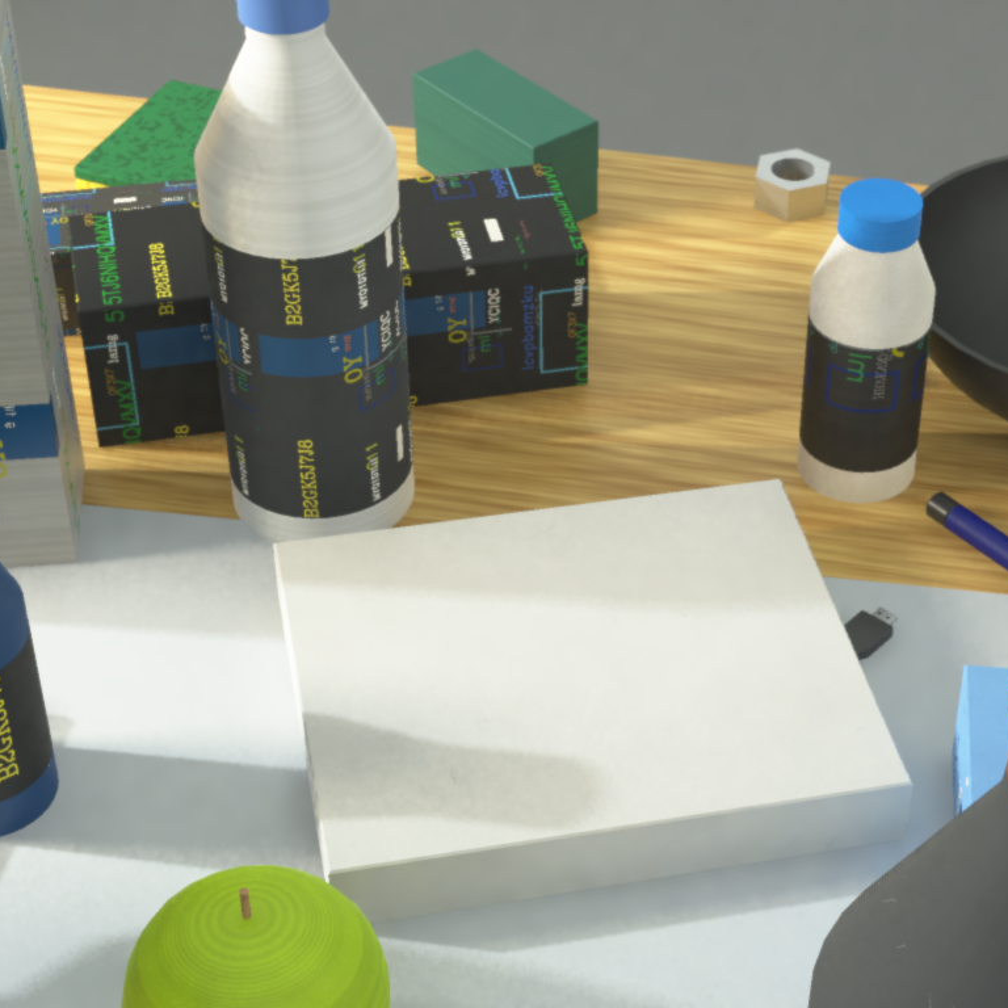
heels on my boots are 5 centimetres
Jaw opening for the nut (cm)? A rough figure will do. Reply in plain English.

Measured across, the nut comes to 3 centimetres.

